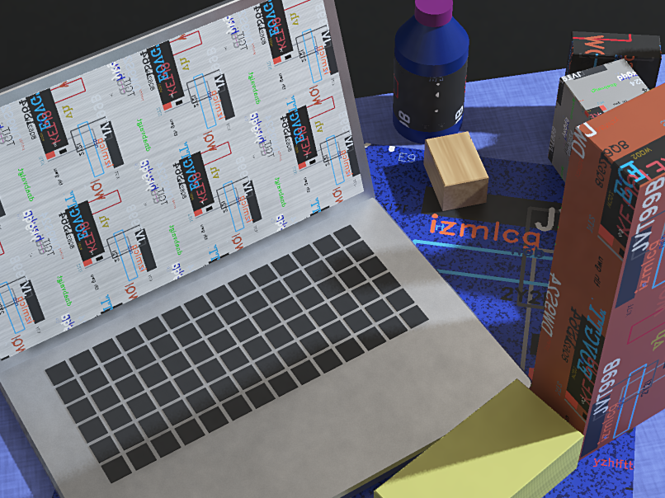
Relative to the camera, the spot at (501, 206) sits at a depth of 44.3 inches.
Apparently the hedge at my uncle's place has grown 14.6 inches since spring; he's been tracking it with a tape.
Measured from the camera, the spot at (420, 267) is 42.1 inches away.
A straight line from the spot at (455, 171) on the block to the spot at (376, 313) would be 5.8 inches long.
